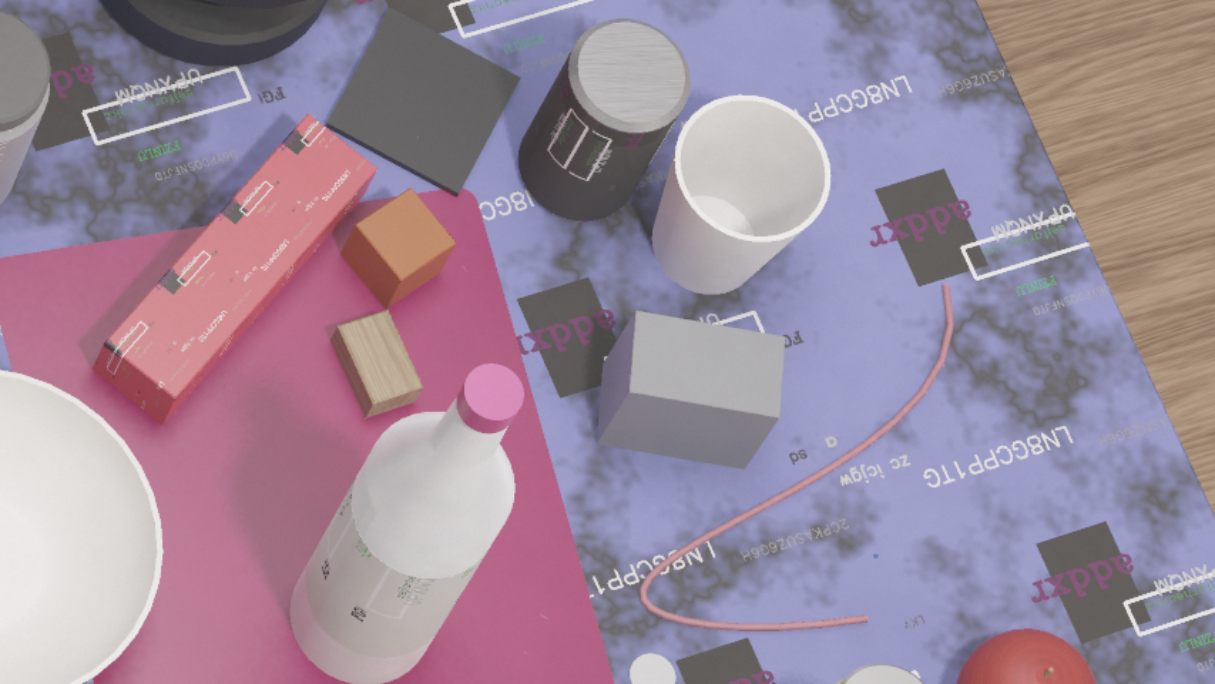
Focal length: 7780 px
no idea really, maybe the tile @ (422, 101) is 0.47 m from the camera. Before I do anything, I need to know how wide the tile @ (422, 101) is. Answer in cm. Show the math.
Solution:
Depth ≈ 417.7 cm
Edges: (358, 67), (487, 136)
Apparent size = sqrt((487 - 358)^2 + (136 - 67)^2) = 146 px
Physical size = depth * apparent size / focal length = 417.7 * 146 / 7780 = 7.8 cm
